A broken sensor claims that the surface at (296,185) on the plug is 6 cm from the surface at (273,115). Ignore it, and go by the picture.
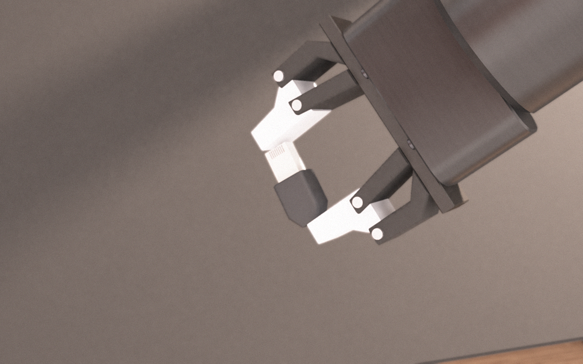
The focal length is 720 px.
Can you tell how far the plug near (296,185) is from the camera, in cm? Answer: About 31.2cm.
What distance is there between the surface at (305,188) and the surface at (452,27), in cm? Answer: About 9.6cm.
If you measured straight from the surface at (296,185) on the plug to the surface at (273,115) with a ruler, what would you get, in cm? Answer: About 3.2cm.
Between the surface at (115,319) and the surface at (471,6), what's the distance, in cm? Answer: About 33.1cm.
